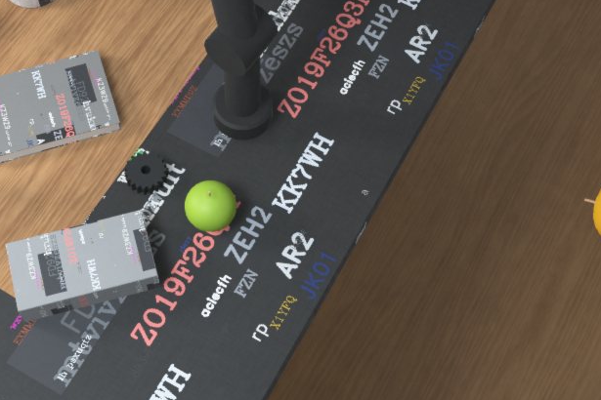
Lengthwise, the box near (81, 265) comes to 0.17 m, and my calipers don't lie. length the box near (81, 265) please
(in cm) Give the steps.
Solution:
True span ≈ 17.0 cm (as stated)
There's nothing to calculate: the length is 17.0 cm.
